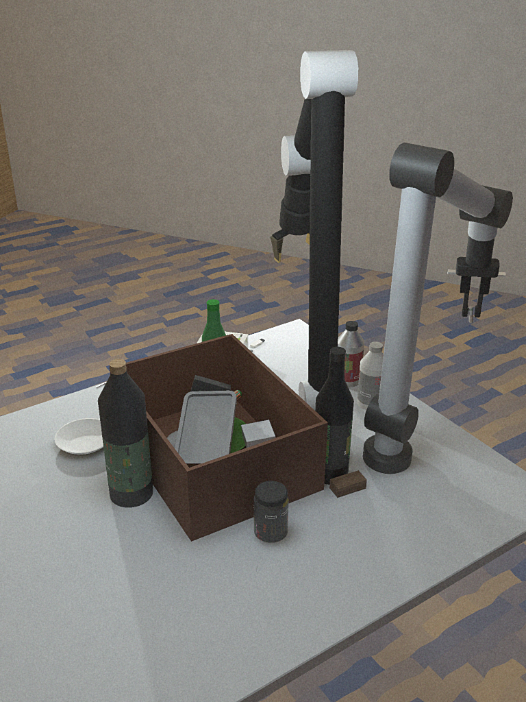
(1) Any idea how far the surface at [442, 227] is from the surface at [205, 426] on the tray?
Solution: 2.99 metres
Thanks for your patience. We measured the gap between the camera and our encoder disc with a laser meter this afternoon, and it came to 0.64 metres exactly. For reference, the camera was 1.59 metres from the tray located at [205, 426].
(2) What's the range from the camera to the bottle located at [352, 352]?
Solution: 1.87 metres
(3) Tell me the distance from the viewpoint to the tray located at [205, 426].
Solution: 1.59 metres
